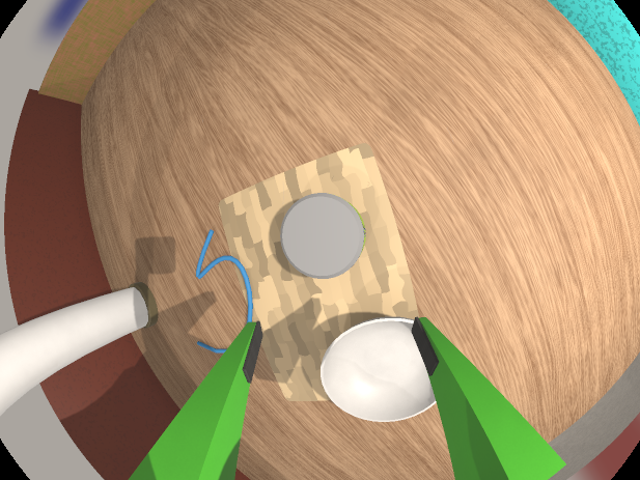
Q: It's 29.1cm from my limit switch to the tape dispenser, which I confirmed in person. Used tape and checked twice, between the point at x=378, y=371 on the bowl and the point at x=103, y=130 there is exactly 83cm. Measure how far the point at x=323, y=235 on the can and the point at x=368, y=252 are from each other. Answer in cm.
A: 5.9cm
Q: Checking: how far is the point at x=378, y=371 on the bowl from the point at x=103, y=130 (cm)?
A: It comes to 83cm.
